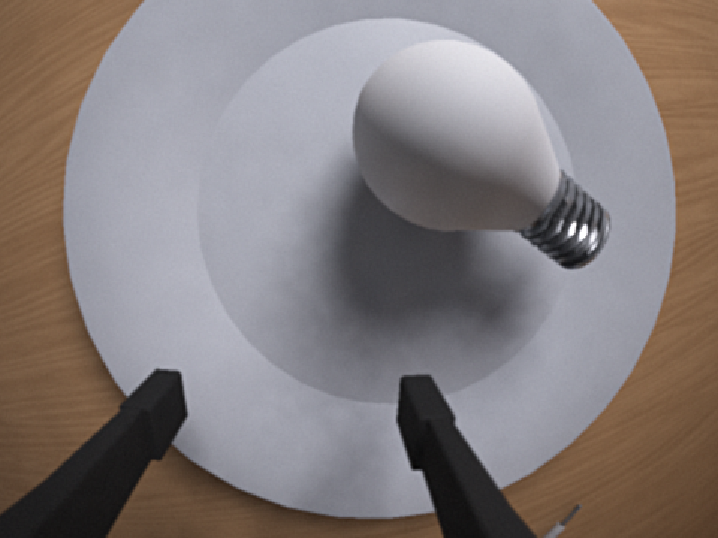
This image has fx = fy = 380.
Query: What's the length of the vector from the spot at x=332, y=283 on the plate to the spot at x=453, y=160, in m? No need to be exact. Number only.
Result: 0.07
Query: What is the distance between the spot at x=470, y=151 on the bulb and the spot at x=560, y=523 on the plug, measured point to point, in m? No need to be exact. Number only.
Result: 0.23
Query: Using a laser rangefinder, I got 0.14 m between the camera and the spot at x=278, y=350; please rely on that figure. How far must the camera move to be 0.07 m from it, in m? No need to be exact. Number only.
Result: 0.07
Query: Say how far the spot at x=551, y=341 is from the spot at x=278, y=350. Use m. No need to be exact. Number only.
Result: 0.11
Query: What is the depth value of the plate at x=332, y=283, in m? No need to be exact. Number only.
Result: 0.14
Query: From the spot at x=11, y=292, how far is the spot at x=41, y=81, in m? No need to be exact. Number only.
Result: 0.11
